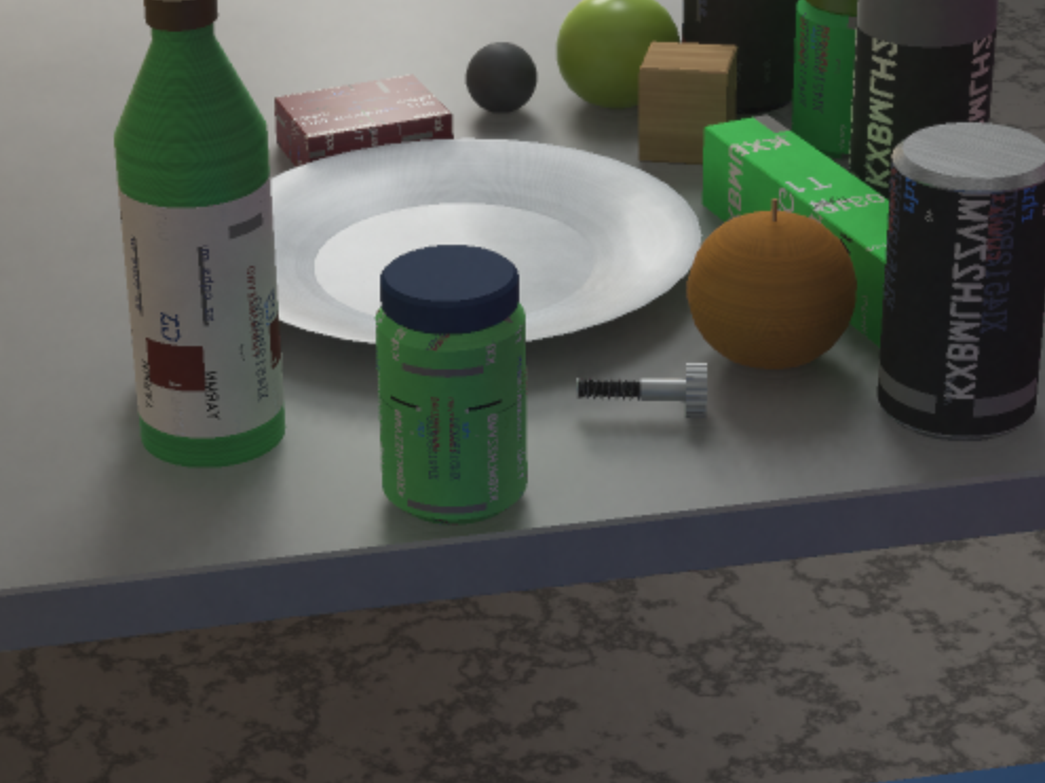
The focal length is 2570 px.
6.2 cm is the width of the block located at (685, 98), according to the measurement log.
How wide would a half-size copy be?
It works out to 3.1 cm.
